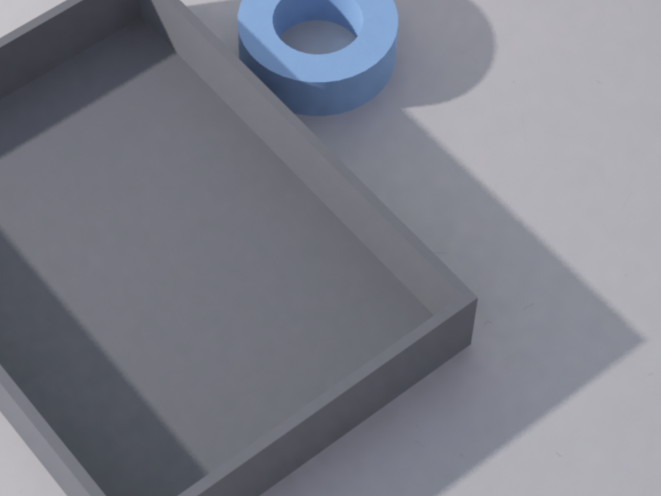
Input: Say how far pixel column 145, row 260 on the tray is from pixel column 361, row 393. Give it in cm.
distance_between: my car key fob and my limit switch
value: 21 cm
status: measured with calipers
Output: 9.3
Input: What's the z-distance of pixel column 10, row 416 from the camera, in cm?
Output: 55.6
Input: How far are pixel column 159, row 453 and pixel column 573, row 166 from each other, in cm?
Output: 17.8
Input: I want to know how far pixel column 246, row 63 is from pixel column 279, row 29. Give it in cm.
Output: 2.5
